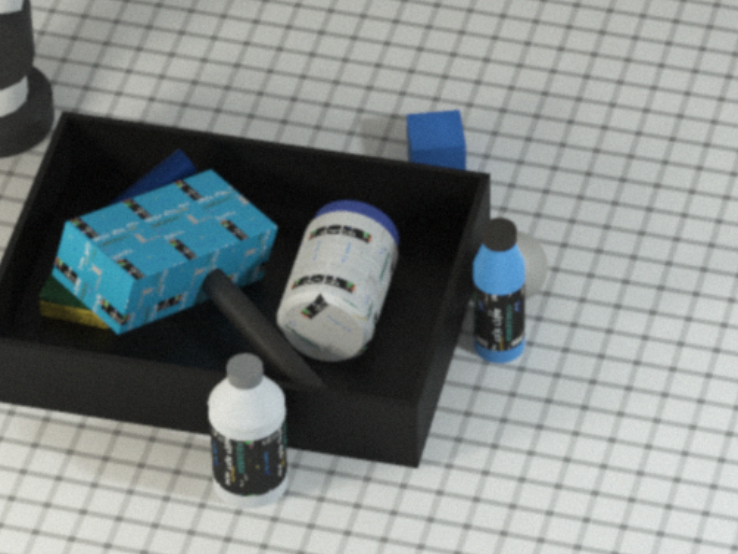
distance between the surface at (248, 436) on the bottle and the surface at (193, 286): 23 centimeters
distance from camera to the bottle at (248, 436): 400 centimeters
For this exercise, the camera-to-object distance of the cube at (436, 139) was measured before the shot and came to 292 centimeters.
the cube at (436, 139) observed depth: 292 centimeters
